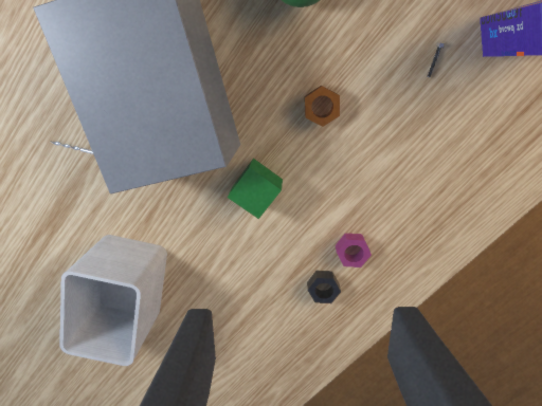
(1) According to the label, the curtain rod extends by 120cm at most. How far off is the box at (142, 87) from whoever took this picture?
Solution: 29.2cm.
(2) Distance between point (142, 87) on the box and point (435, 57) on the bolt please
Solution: 25.7cm.
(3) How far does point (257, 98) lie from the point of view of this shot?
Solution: 37.6cm.
